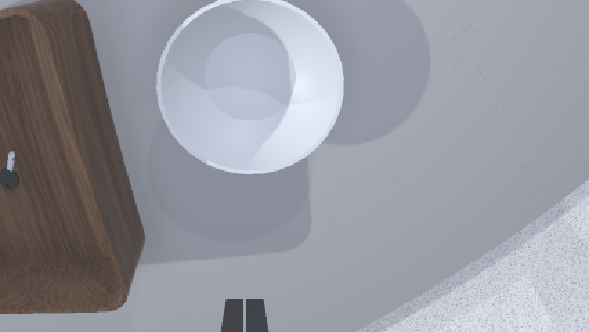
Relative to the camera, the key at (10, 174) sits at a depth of 0.32m.
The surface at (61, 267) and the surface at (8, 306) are 0.07m apart.
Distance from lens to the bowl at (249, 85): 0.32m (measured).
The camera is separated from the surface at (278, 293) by 0.42m.
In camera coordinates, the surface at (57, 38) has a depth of 0.23m.
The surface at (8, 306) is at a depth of 0.31m.
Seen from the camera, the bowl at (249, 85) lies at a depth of 0.32m.
